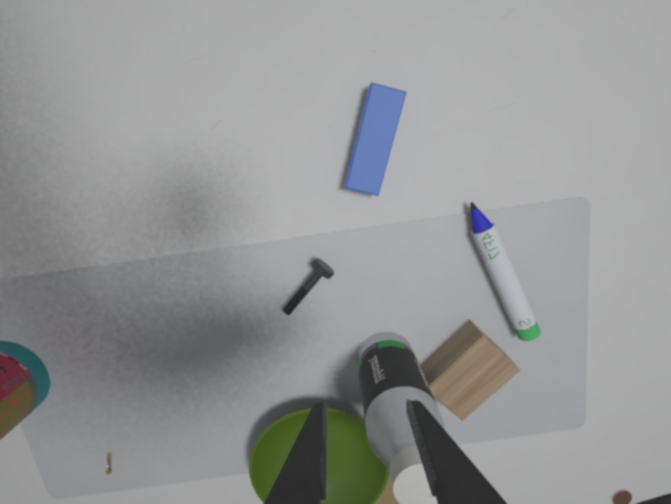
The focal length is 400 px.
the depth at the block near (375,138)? 27.6 centimeters.
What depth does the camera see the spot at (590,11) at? 27.7 centimeters.
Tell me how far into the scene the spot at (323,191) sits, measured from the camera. 30.4 centimeters.
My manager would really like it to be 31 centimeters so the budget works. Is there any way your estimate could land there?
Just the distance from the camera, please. 30.4 centimeters.
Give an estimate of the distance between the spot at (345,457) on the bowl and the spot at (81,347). 24.6 centimeters.
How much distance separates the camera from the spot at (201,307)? 32.4 centimeters.
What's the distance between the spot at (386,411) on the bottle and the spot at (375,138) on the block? 17.9 centimeters.
